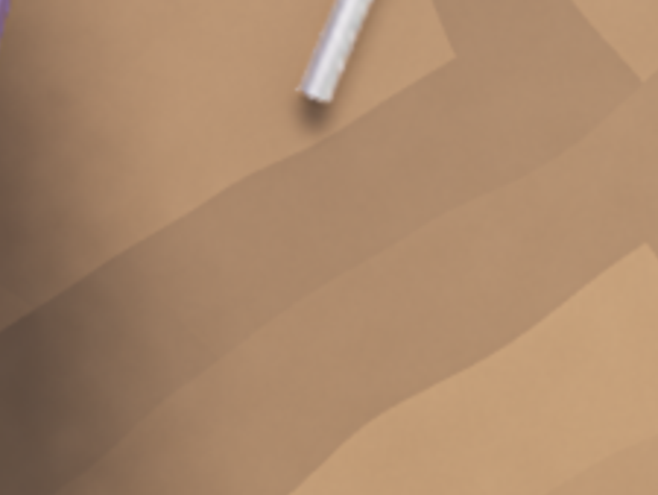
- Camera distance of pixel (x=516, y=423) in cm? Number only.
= 12.9
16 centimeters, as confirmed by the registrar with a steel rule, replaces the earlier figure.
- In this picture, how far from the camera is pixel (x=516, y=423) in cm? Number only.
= 16
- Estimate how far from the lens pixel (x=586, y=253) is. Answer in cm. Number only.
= 15.8
